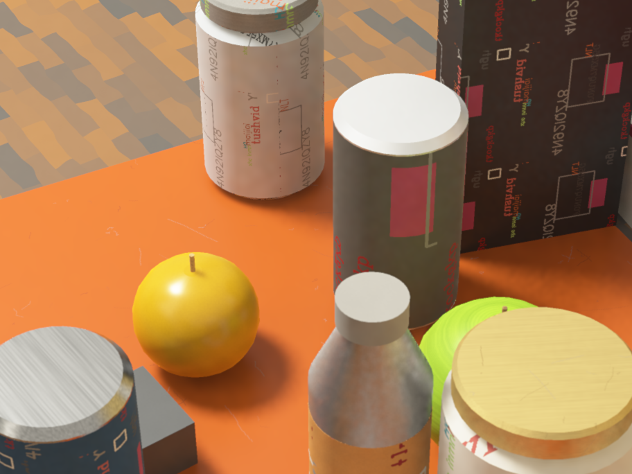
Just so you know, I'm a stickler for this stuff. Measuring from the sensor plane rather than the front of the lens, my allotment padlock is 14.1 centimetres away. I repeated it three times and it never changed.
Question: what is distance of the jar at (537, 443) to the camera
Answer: 63.6 centimetres.

